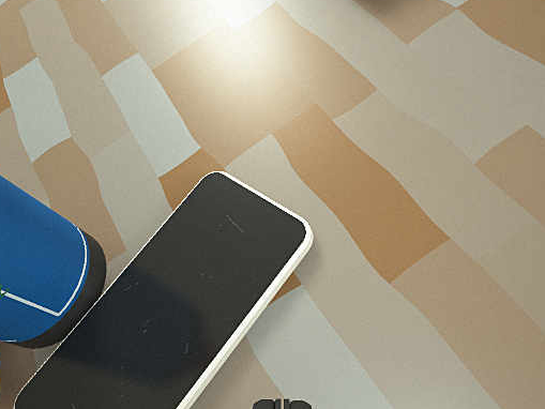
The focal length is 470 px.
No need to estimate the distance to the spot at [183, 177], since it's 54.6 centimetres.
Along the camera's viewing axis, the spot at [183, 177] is 54.6 centimetres out.
